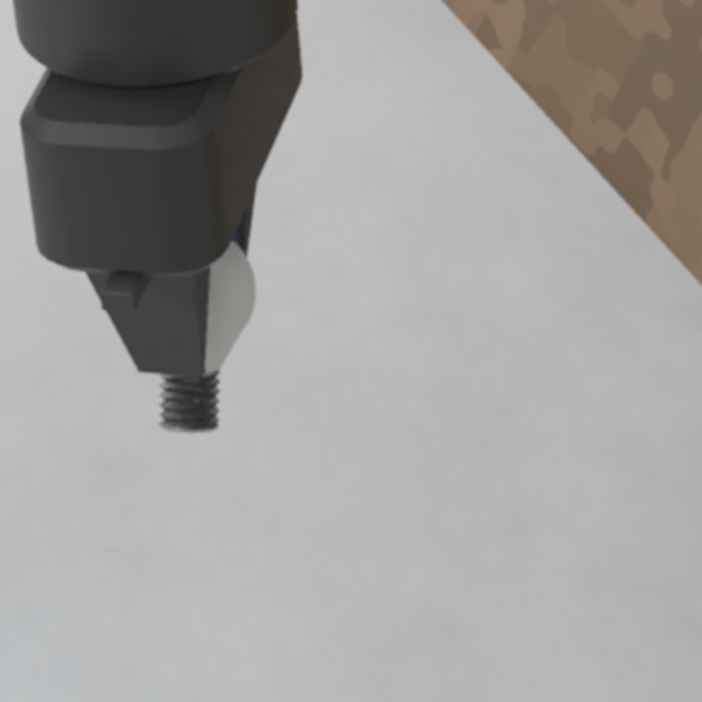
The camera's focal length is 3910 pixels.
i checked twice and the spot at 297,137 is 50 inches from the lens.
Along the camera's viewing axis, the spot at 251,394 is 47 inches out.
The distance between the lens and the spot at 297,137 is 50 inches.
